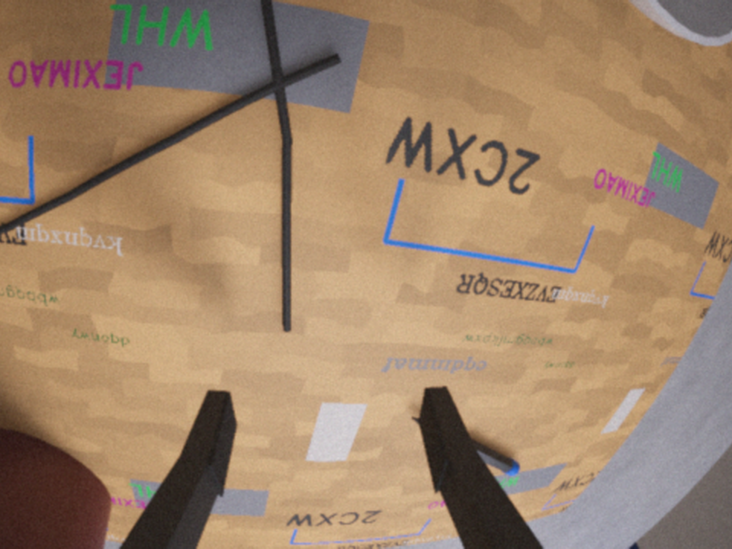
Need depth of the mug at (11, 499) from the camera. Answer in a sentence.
The depth is 108 mm.
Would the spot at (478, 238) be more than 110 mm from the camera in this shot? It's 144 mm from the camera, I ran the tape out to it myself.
Yes
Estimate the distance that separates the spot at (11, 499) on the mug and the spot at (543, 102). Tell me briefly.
Straight line: 257 mm.
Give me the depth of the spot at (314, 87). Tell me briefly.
Depth: 108 mm.
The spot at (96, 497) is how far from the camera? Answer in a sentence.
The camera is 151 mm from the spot at (96, 497).
